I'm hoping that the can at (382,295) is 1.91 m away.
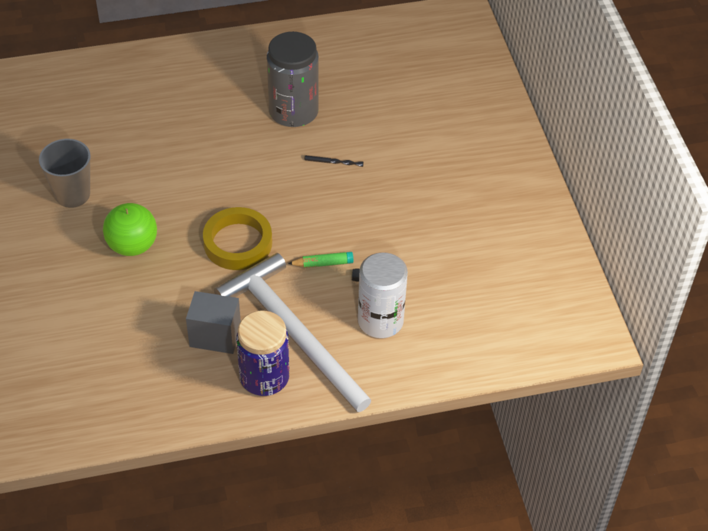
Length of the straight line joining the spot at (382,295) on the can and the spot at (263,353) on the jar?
0.19 m
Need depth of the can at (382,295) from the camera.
1.88 m
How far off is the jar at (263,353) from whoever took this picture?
1.82 m
